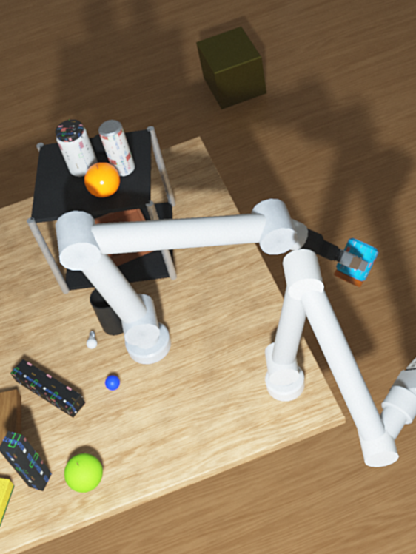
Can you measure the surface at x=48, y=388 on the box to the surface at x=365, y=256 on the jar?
The Euclidean distance from the surface at x=48, y=388 on the box to the surface at x=365, y=256 on the jar measures 0.78 m.
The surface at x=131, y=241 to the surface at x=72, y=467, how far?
The distance from the surface at x=131, y=241 to the surface at x=72, y=467 is 0.49 m.
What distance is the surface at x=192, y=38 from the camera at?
Measured from the camera, the surface at x=192, y=38 is 3.97 m away.
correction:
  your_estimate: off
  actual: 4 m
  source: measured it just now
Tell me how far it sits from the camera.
The depth of the surface at x=192, y=38 is 4 m.
